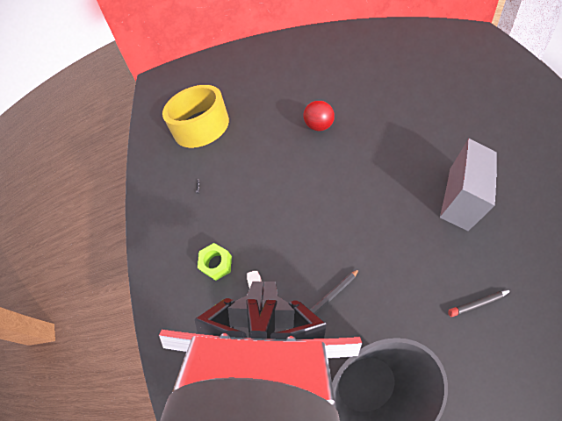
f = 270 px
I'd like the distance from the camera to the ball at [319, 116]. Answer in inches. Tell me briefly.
About 13.3 inches from the camera.
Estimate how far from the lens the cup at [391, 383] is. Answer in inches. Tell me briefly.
Looks like 8.2 inches.
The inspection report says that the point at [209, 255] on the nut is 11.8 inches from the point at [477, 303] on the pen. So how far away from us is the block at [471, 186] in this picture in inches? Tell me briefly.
9.3 inches from the camera.
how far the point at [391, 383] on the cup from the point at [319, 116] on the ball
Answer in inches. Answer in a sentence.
I get 12.7 inches.
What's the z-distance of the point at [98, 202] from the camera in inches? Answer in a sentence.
It's 60.8 inches away.
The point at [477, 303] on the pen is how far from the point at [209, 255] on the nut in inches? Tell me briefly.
Straight line: 11.8 inches.
